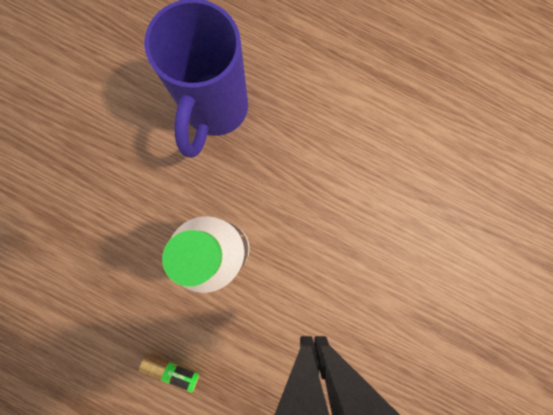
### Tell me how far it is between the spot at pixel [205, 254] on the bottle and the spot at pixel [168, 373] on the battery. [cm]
15.4 centimetres

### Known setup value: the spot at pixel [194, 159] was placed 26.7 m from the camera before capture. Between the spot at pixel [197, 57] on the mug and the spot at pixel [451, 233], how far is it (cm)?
29.3 centimetres

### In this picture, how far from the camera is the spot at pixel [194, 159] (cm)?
That 26.7 m doesn't fit this picture. I'd estimate 26.7 centimetres.

